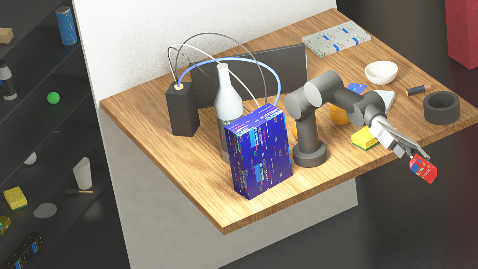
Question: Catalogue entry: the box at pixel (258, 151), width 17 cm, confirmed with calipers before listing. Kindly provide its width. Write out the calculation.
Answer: Physical size ≈ 17.0 cm (given)
No estimate is needed, so the answer is 17.0 cm.
